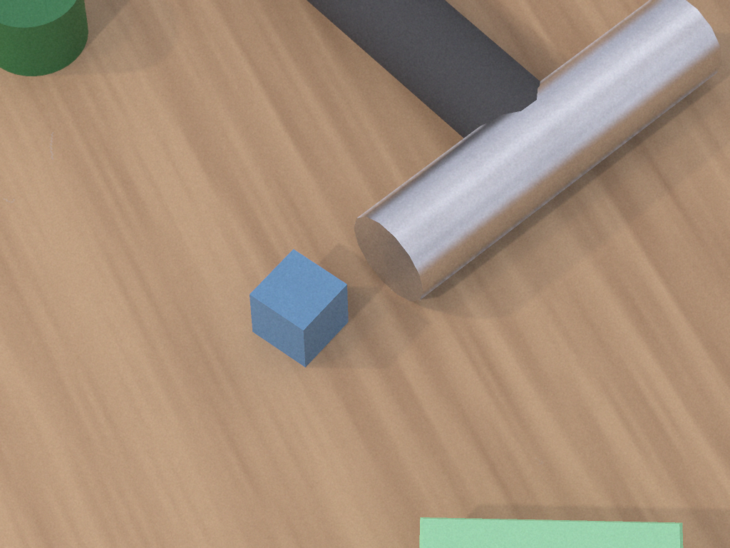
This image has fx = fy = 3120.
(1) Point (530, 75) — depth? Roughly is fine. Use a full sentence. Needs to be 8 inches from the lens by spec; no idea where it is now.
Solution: Point (530, 75) has a depth from the camera of 33 inches.
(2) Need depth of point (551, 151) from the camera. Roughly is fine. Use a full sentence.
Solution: The depth of point (551, 151) is 32 inches.
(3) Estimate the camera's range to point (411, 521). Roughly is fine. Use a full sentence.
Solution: In camera coordinates, point (411, 521) has a depth of 31 inches.
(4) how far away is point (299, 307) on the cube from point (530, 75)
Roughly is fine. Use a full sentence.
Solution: Between point (299, 307) on the cube and point (530, 75), the distance is 4 inches.
